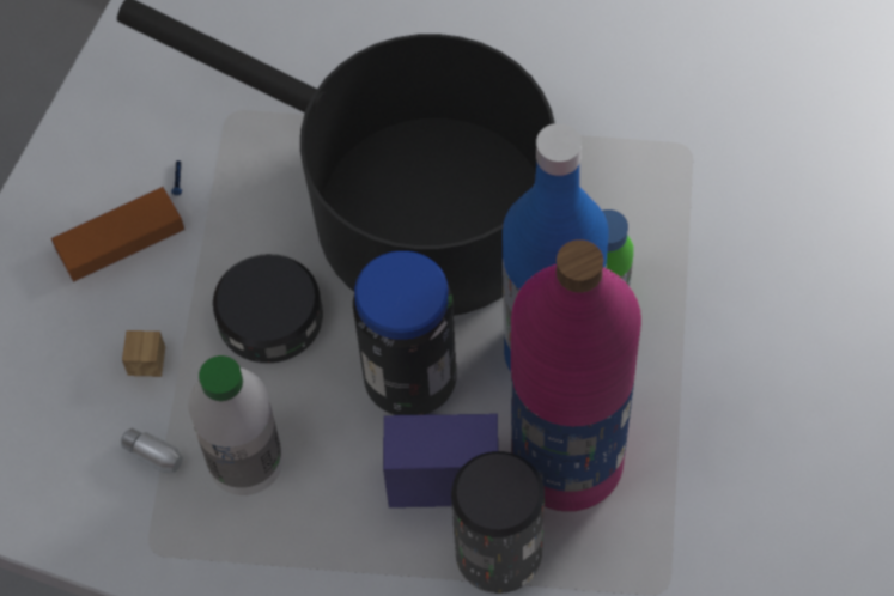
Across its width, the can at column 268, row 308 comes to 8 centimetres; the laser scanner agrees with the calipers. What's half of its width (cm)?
4 centimetres.
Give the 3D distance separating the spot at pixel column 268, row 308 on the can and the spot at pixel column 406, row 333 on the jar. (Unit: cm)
Roughly 17 centimetres.
